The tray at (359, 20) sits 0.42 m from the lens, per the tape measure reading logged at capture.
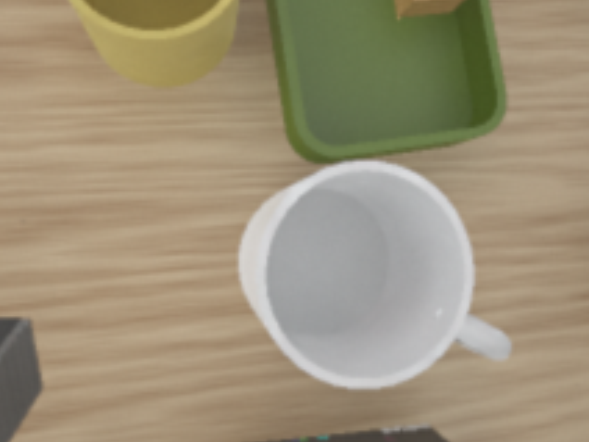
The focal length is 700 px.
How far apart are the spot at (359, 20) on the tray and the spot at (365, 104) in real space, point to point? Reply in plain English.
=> A straight line from the spot at (359, 20) on the tray to the spot at (365, 104) would be 0.05 m long.
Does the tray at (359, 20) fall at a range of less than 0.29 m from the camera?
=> no
